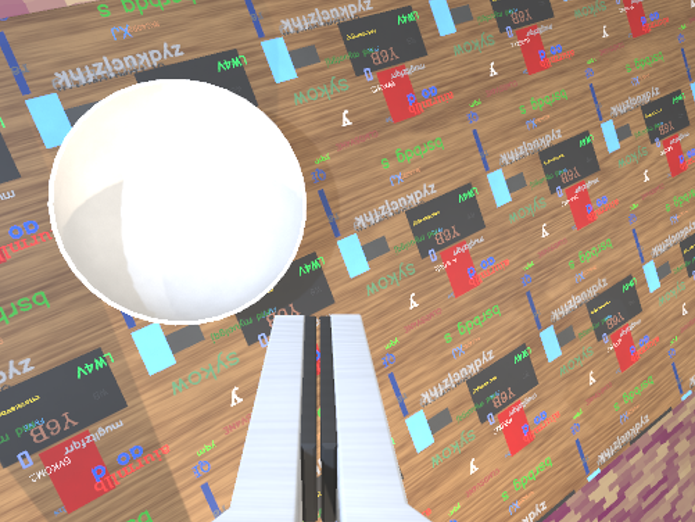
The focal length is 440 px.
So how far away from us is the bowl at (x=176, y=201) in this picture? I'd estimate 38.9 centimetres.
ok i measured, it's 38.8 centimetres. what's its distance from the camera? Using the given value, 38.8 centimetres.
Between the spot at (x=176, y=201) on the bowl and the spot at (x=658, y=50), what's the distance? I get 72.2 centimetres.
